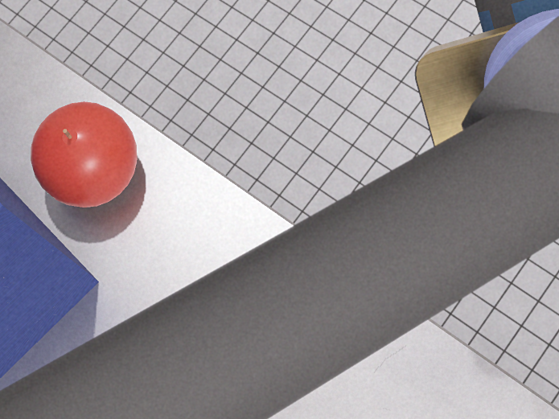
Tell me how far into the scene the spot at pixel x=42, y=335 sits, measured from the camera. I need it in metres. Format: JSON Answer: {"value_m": 0.563}
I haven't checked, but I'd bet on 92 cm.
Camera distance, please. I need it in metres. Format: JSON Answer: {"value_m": 0.563}
